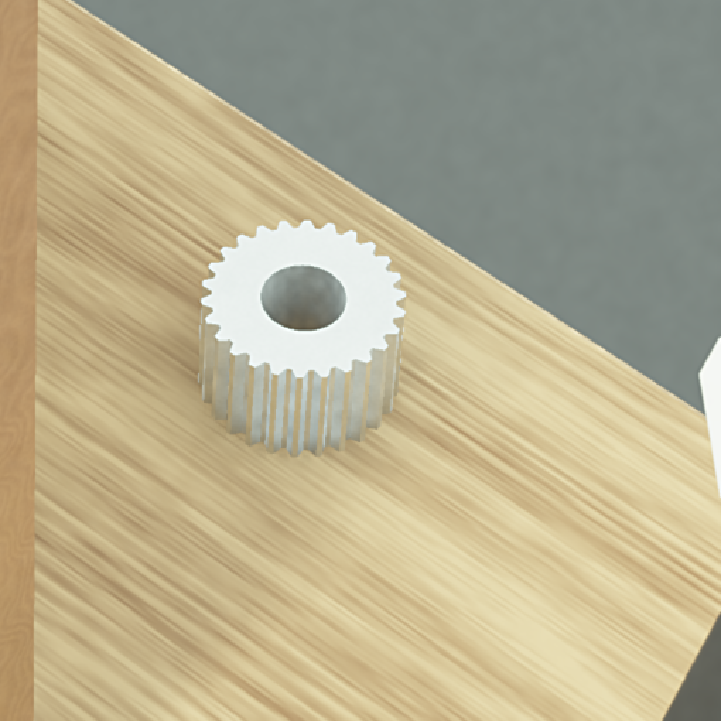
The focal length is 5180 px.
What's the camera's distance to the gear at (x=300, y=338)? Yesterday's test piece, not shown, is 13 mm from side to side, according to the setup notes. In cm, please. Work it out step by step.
Actual size ≈ 3.3 cm
Edges: (202, 331), (400, 346)
Apparent size = sqrt((400 - 202)^2 + (346 - 331)^2) = 199 px
Distance from the camera = focal length * actual size / apparent size = 5180 * 3.3 / 199 = 85.9 cm
